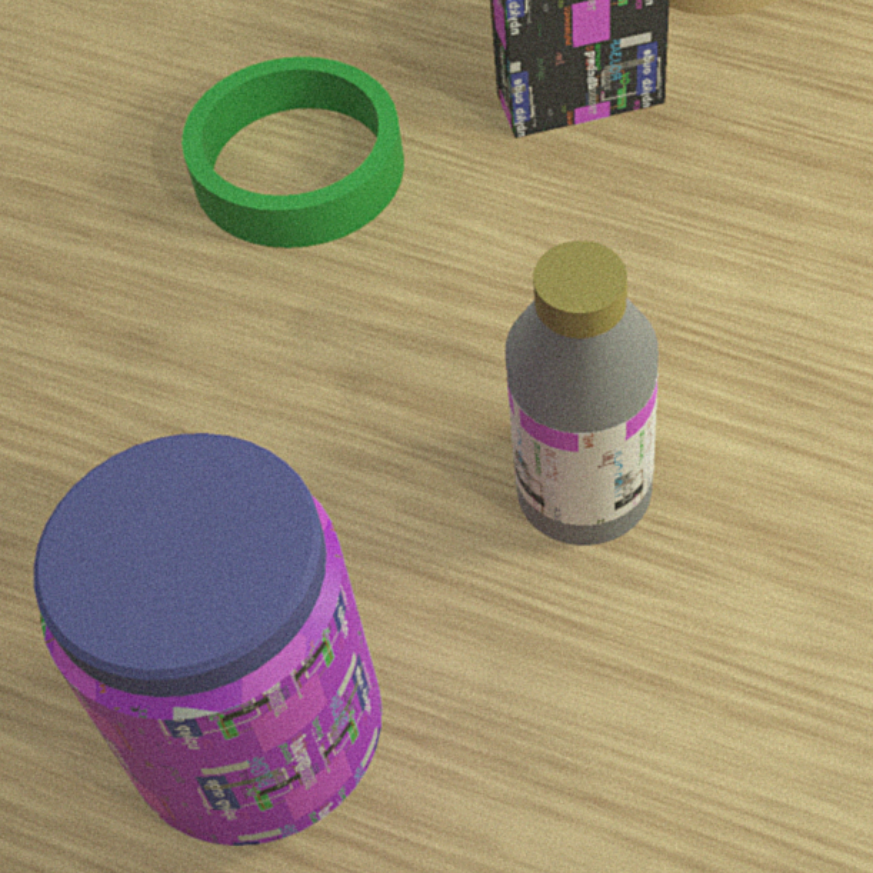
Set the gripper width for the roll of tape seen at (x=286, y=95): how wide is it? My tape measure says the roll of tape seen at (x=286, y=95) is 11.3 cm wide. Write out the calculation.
Physical span = 11.3 cm (as stated)
Answer: 11.3 cm
